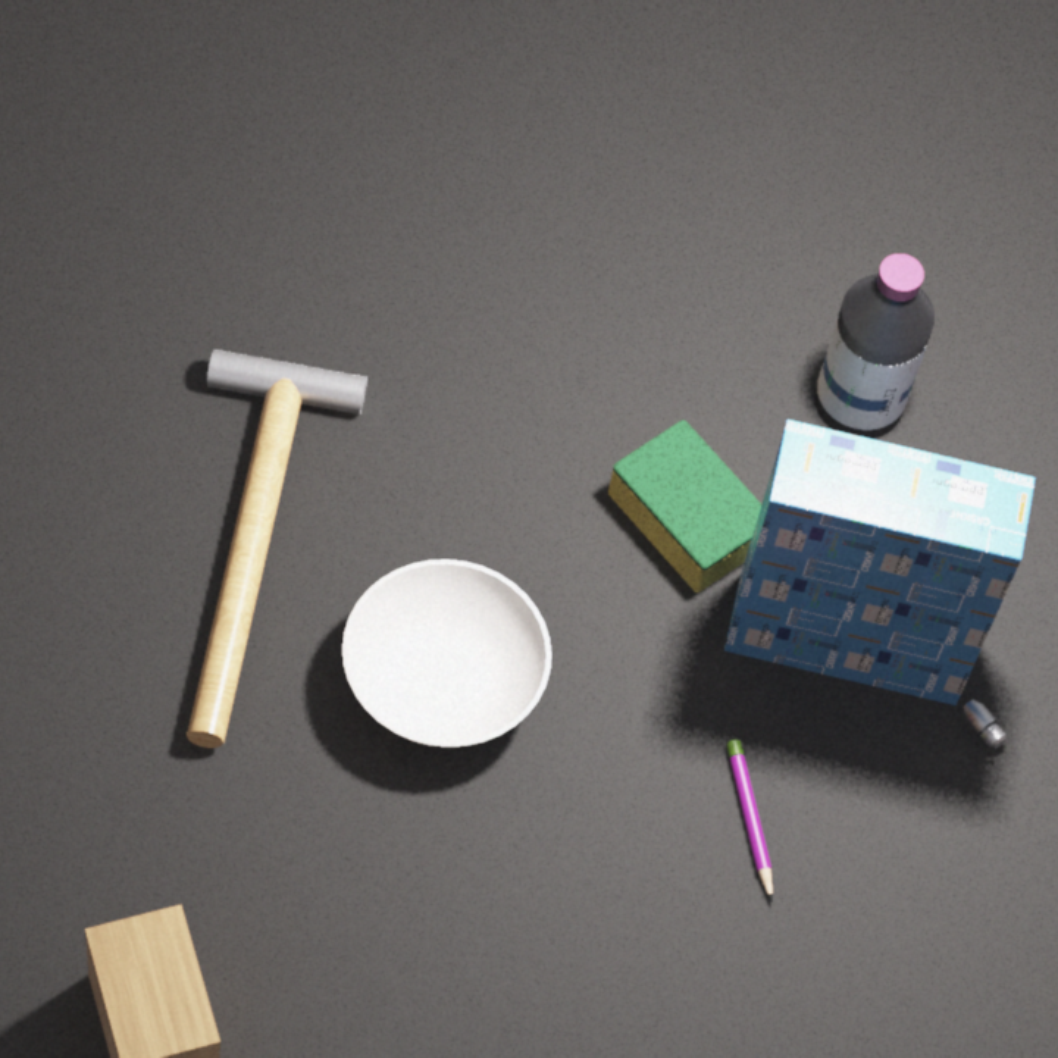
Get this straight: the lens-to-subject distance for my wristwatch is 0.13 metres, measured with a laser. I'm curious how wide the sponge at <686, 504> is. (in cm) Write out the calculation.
Distance from the camera ≈ 235.7 cm
Edges: (650, 539), (729, 469)
Span in the image = √((729 − 650)² + (539 − 469)²) = 106 px
Focal length ≈ 3380 px
Actual span = distance from the camera × span in the image ÷ focal length = 235.7 × 106 ÷ 3380 = 7.4 cm
